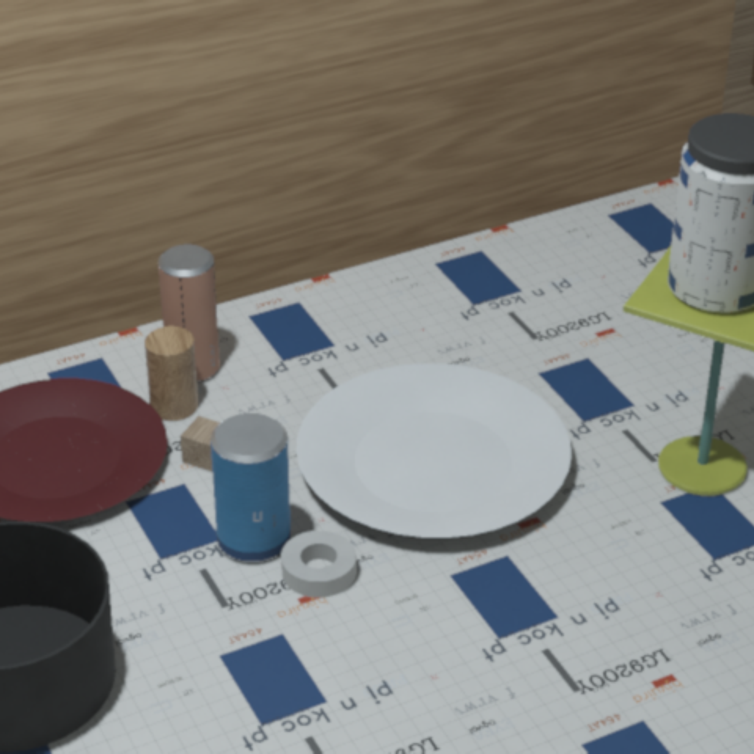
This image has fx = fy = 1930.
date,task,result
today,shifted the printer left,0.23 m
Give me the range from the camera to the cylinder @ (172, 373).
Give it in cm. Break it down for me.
True size ≈ 9.0 cm
Endpoints: (168, 327), (174, 419)
Size in the image = √((174 − 168)² + (419 − 327)²) = 92 px
Distance = focal length × true size ÷ size in the image = 1930 × 9.0 ÷ 92 = 188.8 cm
